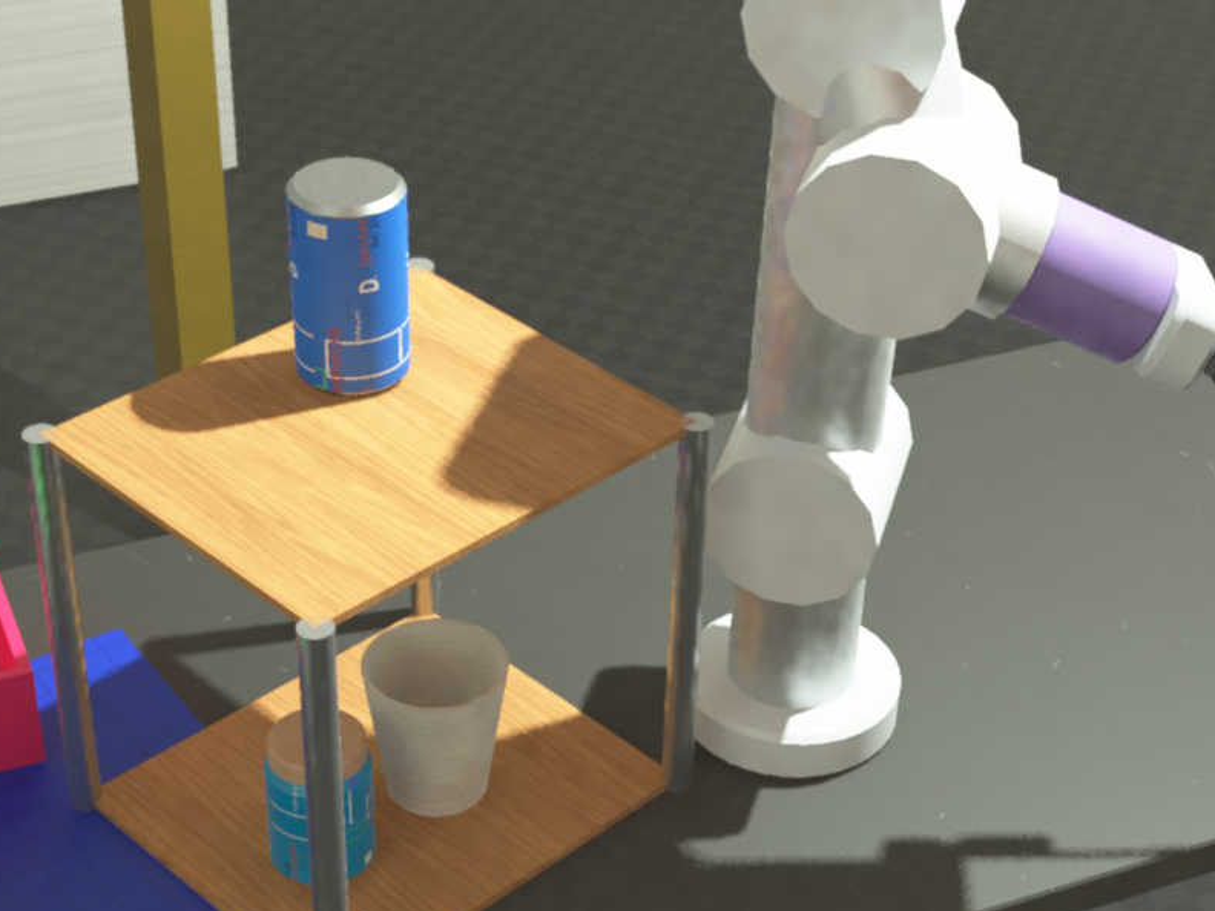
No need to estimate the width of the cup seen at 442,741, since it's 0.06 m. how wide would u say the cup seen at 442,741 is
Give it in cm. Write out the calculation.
Real size ≈ 6.0 cm (your figure)
No estimate is needed, so the answer is 6.0 cm.
